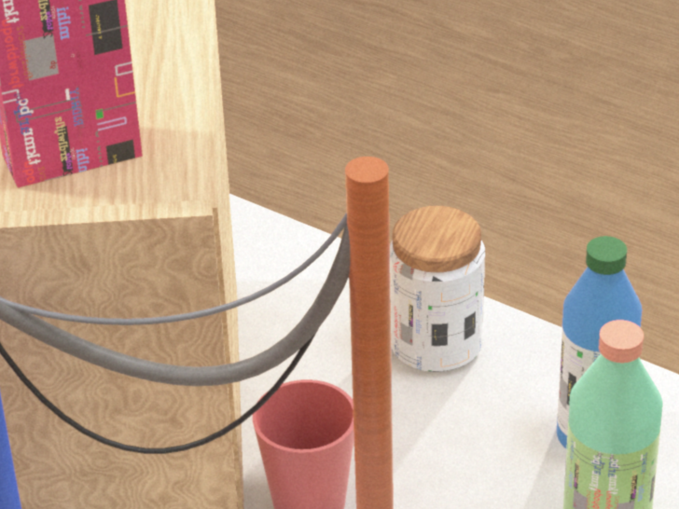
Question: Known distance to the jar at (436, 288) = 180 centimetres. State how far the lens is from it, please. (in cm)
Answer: The camera is 180 centimetres from the jar at (436, 288).

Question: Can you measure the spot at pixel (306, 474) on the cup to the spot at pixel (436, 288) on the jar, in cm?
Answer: Straight line: 23 centimetres.

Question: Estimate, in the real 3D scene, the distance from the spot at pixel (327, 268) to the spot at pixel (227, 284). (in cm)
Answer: It comes to 37 centimetres.

